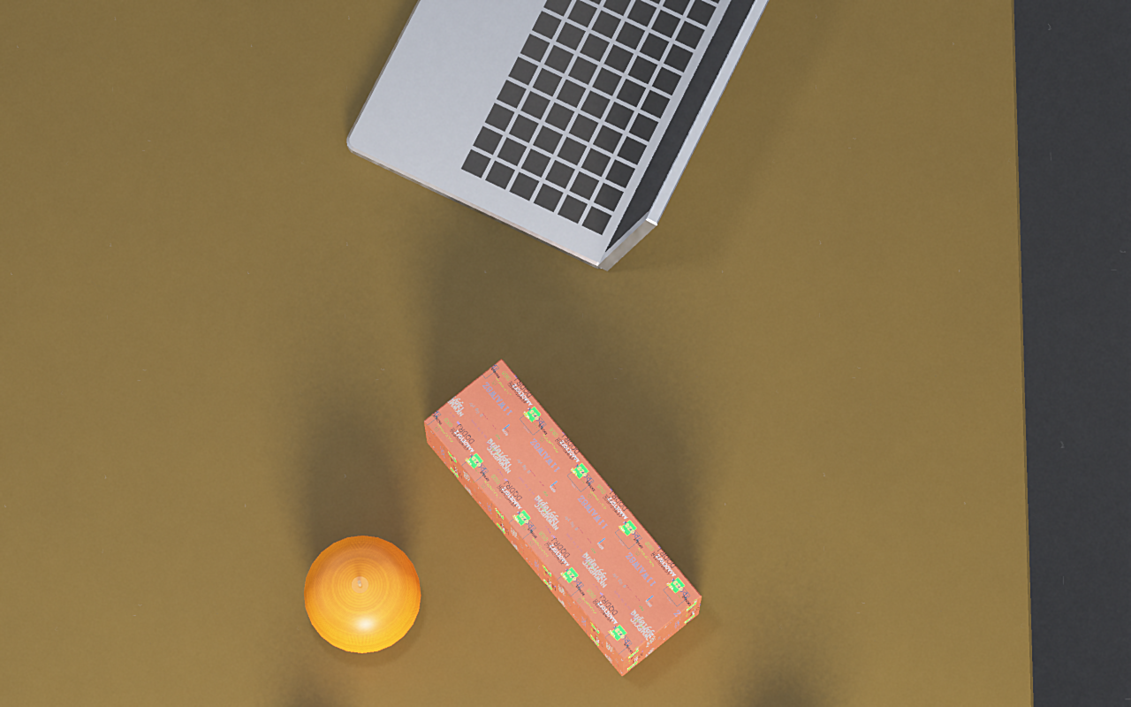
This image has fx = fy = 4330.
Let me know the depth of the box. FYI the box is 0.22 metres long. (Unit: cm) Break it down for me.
Real size ≈ 22.0 cm (given)
Endpoints: (458, 393), (665, 640)
Size in the image = √((665 − 458)² + (640 − 393)²) = 322 px
Distance from the camera = focal length × real size ÷ size in the image = 4330 × 22.0 ÷ 322 = 295.8 cm
